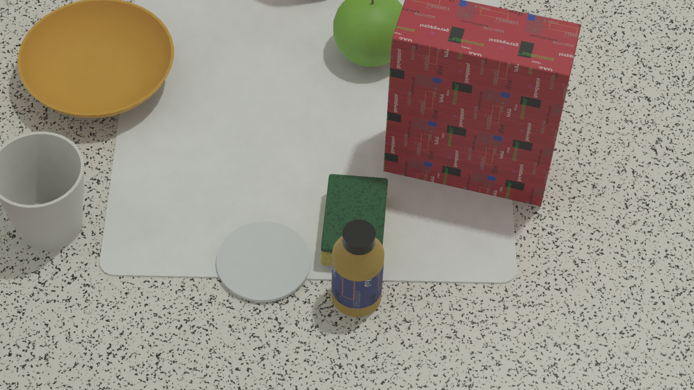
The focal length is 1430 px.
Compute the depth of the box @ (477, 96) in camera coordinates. Approximately 1.32 meters.
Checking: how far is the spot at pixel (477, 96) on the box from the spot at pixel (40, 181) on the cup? Roughly 0.44 meters in a straight line.
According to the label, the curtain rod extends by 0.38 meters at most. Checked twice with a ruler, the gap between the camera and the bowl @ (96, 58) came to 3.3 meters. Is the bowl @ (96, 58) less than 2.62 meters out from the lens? No.
